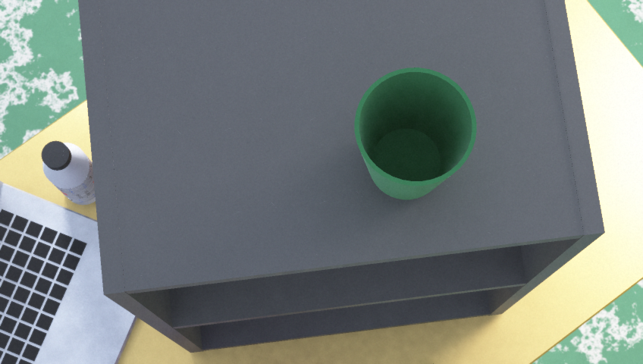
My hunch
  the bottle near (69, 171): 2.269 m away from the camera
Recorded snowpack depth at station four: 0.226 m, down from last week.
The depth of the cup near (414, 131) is 0.915 m.
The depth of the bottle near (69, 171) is 1.357 m.
